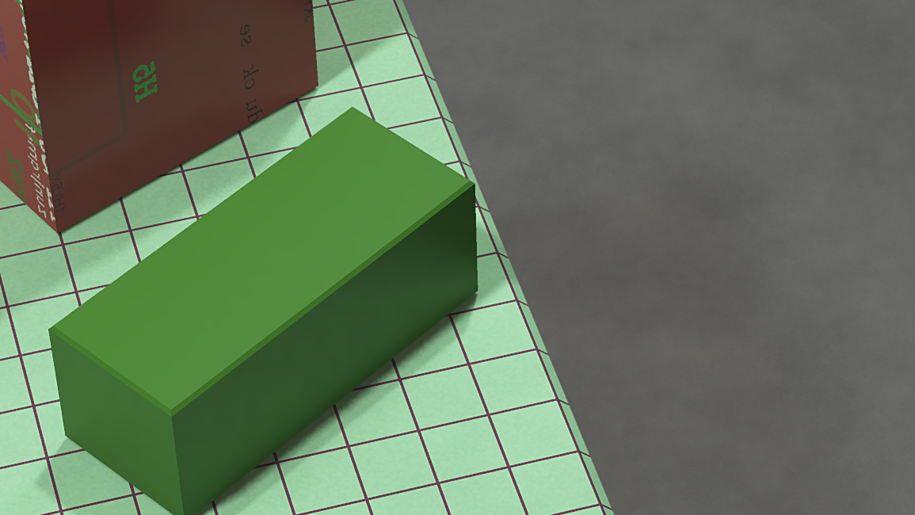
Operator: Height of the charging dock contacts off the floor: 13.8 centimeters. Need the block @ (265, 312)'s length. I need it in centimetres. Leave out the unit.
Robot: 7.8
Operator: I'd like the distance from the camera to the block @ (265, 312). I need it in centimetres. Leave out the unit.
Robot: 55.8
